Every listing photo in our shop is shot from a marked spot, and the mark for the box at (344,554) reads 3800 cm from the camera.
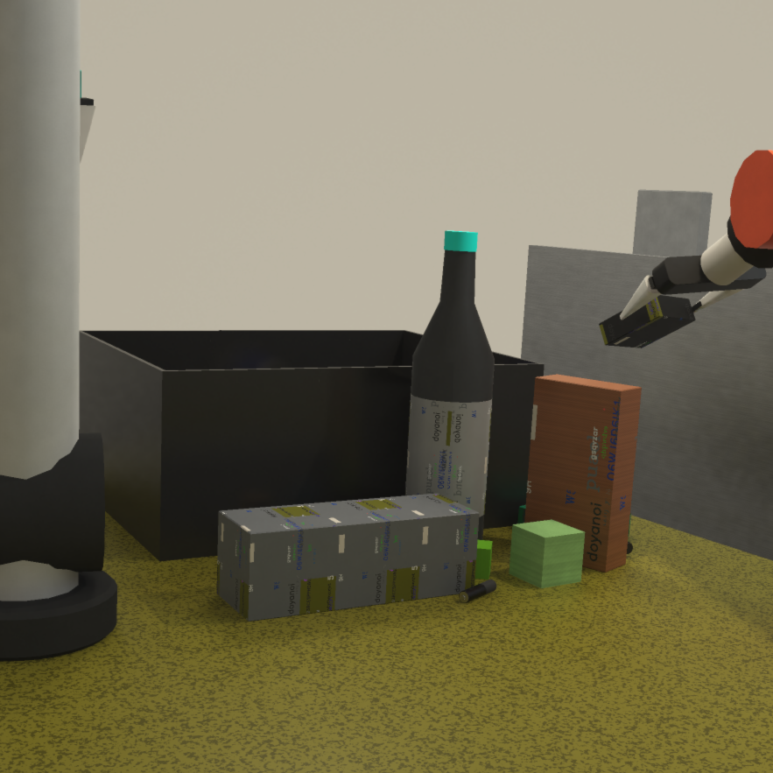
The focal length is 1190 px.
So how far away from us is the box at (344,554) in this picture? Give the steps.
3800 cm can't be right, so I'll go by the picture.
Real span ~ 9.4 cm
Edges: (343, 500), (352, 608)
Apparent span = sqrt((352 - 343)**2 + (608 - 500)**2) = 108 px
Depth = focal length * real span / apparent span = 1190 * 9.4 / 108 = 103.6 cm
